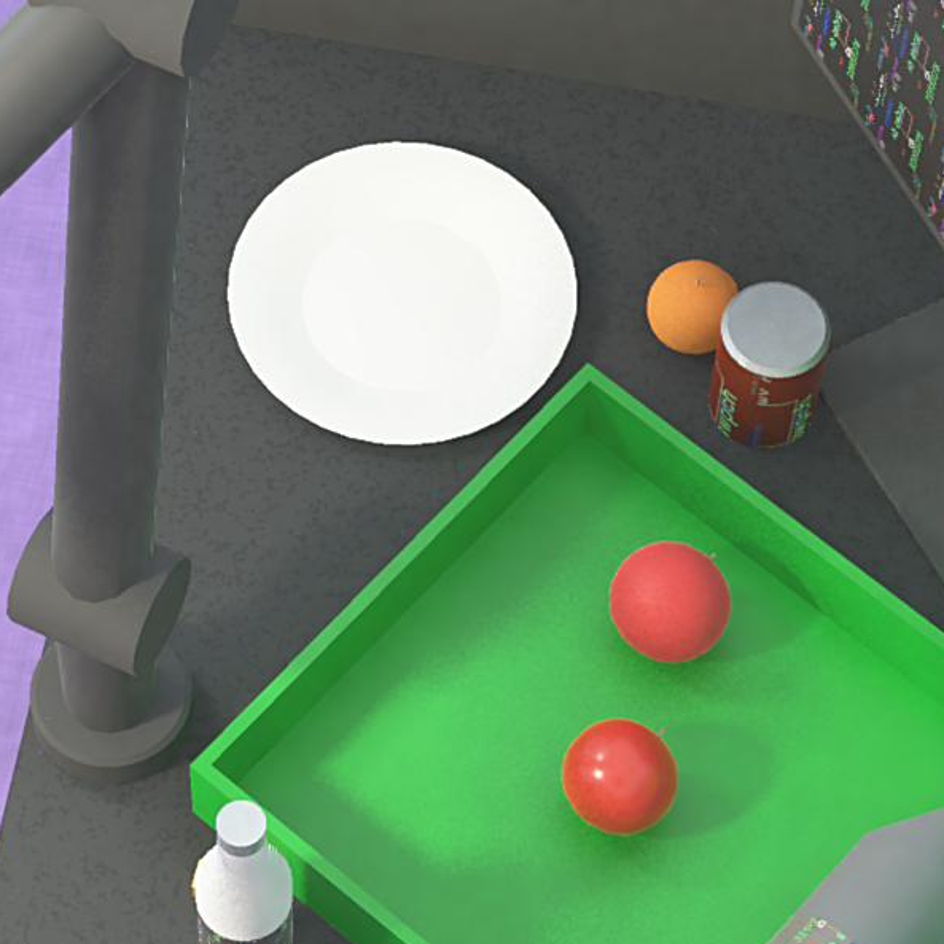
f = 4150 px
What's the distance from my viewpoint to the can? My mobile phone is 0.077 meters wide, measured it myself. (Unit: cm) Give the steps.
Real size ≈ 7.2 cm
Edge pixels: (716, 355), (821, 376)
Apparent size = √((821 − 716)² + (376 − 355)²) = 107 px
Distance = focal length × real size / apparent size = 4150 × 7.2 / 107 = 279.3 cm
